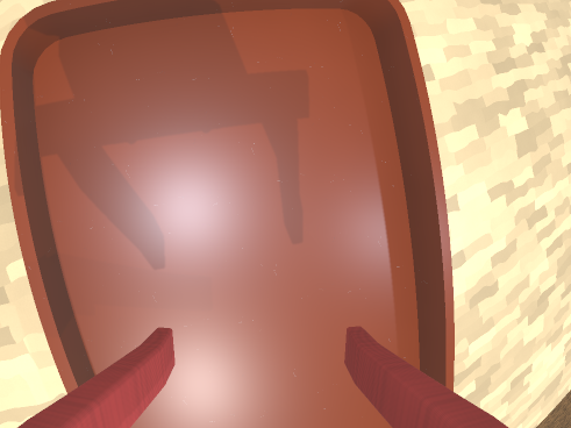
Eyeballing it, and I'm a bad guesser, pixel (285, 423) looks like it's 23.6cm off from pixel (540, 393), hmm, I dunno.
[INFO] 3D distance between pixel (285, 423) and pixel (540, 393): 27.9cm
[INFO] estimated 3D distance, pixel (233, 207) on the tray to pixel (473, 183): 16.1cm
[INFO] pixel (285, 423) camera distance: 19.3cm
